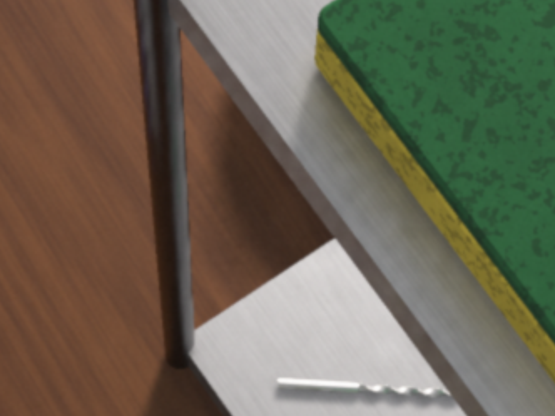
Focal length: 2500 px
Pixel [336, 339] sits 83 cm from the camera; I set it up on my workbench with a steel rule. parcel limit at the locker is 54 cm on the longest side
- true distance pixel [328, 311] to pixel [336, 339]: 1 cm
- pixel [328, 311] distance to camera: 83 cm
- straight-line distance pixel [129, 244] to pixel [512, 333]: 35 cm
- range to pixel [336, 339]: 83 cm
